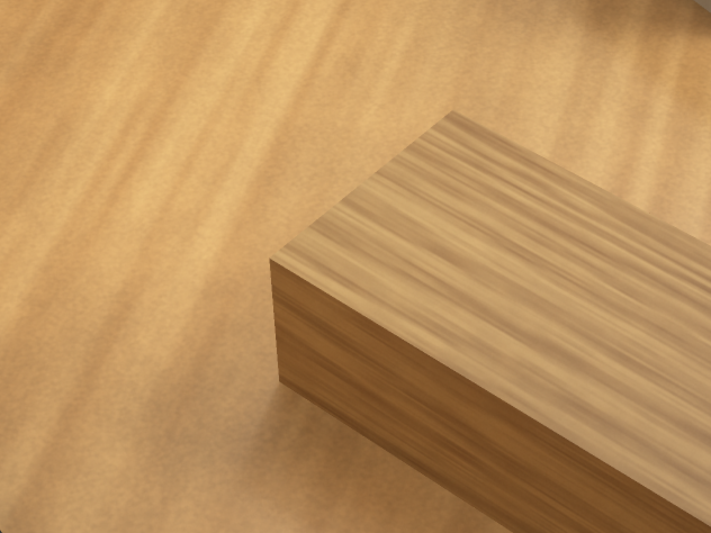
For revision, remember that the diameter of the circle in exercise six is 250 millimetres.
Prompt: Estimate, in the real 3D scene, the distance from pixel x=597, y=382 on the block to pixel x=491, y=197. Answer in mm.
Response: 31 mm

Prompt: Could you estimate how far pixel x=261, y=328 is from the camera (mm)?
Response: 235 mm

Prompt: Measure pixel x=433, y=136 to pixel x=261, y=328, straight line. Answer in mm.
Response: 33 mm

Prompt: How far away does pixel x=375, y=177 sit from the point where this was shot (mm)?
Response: 223 mm

